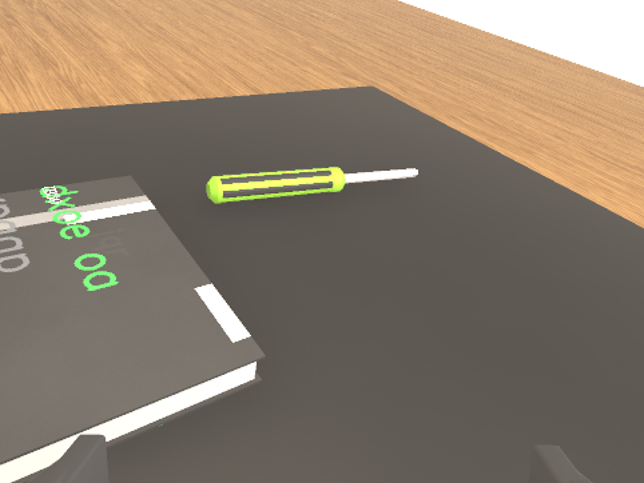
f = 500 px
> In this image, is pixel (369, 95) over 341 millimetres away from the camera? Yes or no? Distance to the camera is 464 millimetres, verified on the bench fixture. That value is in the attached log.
Yes
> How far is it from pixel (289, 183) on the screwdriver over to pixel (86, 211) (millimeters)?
103 millimetres
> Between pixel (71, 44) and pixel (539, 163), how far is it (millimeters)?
2377 millimetres
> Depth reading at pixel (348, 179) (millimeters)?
295 millimetres
